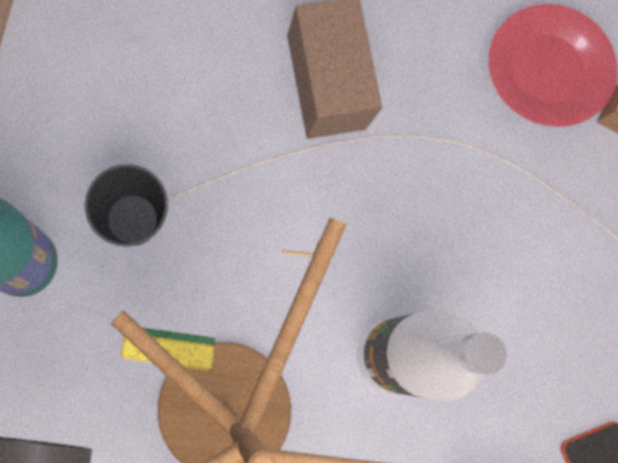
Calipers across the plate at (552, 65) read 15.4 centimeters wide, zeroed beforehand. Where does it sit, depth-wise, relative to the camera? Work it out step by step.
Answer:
Real size ~ 15.4 cm (your figure)
Opposite edges: (489, 65), (617, 65)
Size in the image = 617 - 489 = 128 px
Focal length ~ 880 px
Distance from the camera = focal length * real size / size in the image = 880 * 15.4 / 128 = 105.9 cm
